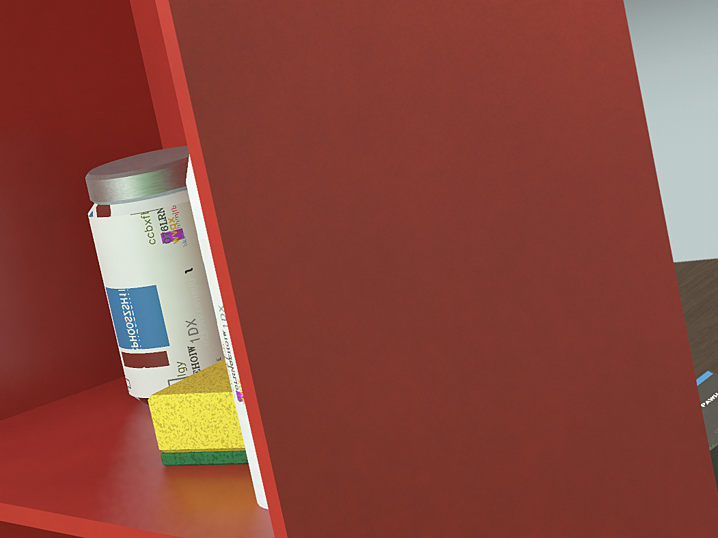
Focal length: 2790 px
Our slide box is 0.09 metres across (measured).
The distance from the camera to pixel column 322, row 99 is 1.07 metres.
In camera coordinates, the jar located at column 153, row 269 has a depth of 1.353 metres.
